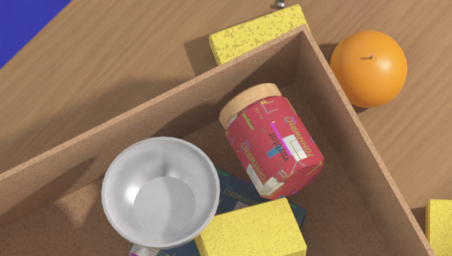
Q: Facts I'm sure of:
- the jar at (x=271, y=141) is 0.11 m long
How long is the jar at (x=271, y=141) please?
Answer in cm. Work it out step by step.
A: True size ≈ 11.0 cm, as given
No estimate is needed, so the answer is 11.0 cm.
